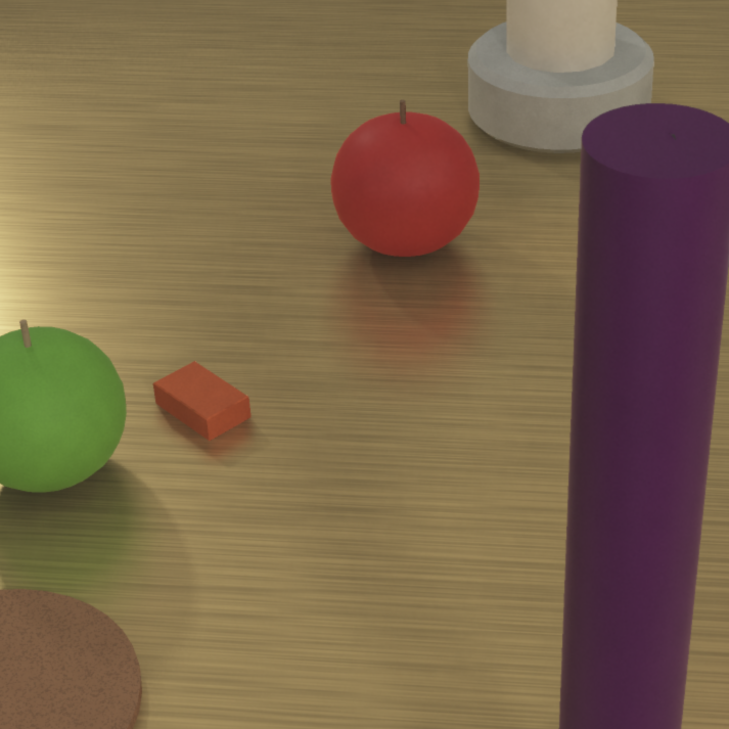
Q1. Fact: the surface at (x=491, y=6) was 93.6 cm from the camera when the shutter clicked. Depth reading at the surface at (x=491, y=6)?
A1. 93.6 cm

